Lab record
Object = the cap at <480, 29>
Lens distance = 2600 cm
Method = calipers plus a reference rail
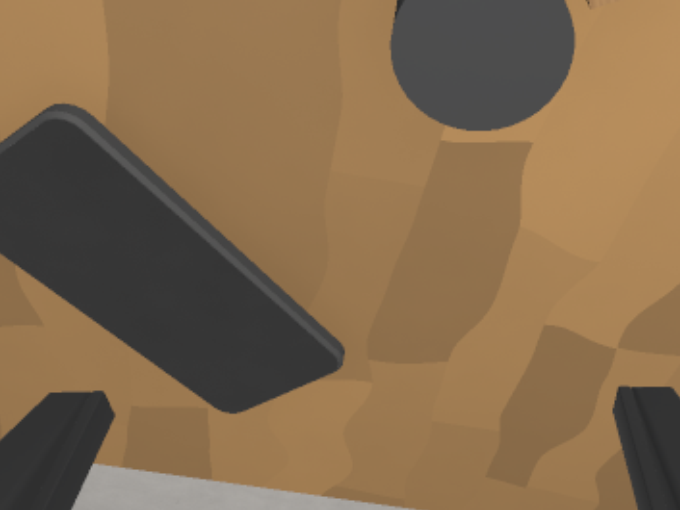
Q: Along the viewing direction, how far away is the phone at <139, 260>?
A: 25.6 cm
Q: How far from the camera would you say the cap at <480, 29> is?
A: It looks closer to 15.8 cm, so I'd double-check that 2600 cm.
